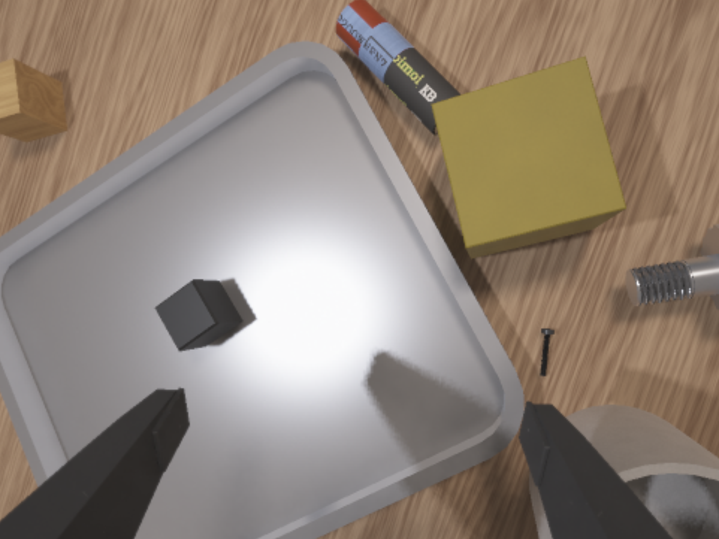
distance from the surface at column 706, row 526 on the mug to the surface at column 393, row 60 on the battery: 238 millimeters
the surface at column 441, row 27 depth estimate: 238 millimeters
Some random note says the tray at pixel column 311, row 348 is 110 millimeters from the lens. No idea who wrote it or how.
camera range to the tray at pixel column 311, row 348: 243 millimeters
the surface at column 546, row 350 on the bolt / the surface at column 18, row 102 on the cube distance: 292 millimeters
